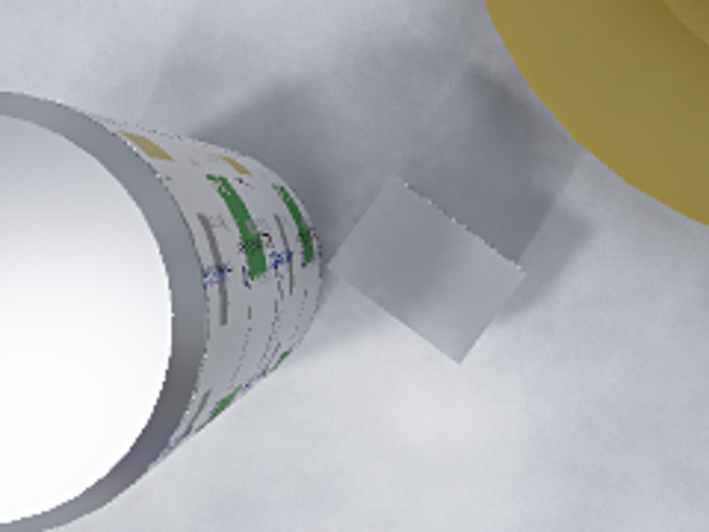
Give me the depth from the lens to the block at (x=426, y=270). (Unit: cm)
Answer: 19.2 centimeters.
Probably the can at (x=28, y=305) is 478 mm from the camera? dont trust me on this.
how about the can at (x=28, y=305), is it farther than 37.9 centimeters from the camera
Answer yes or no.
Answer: No.
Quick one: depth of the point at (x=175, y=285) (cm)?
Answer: Roughly 12.6 centimeters.
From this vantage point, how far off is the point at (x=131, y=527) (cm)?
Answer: Looks like 24.8 centimeters.
